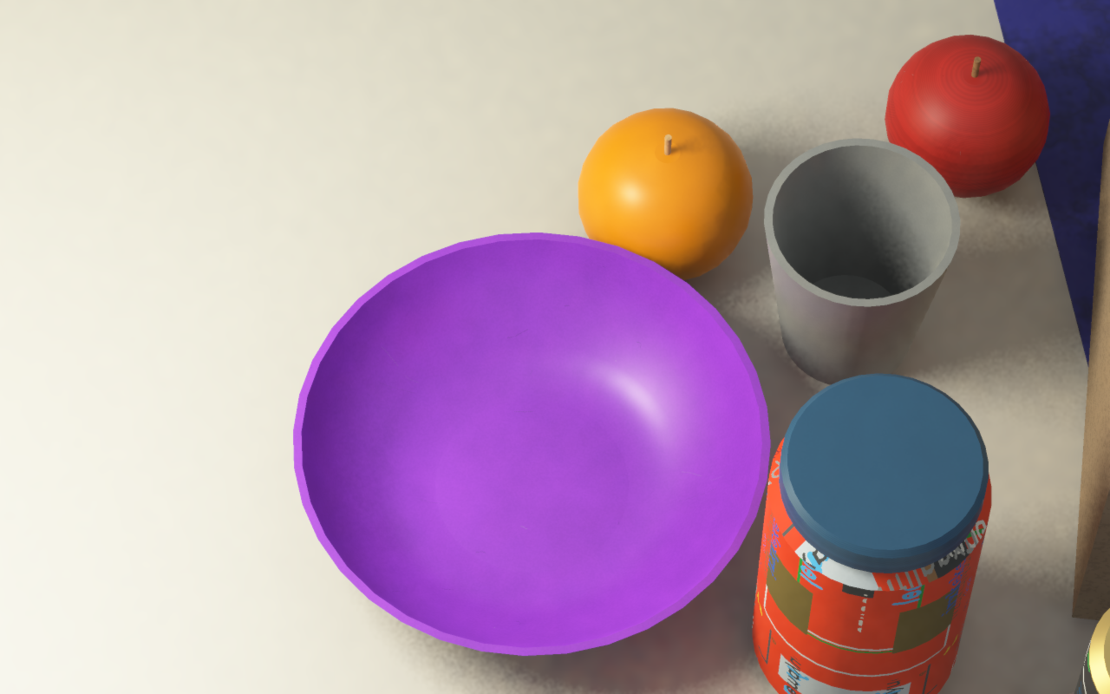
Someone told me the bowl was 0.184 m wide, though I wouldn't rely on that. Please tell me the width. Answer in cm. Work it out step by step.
Distance from the camera ~ 130.0 cm
Edges: (294, 455), (768, 432)
Size in pixels = sqrt((768 - 294)**2 + (455 - 432)**2) = 475 px
Focal length ~ 3690 px
Real size = distance from the camera * size in pixels / focal length = 130.0 * 475 / 3690 = 16.7 cm
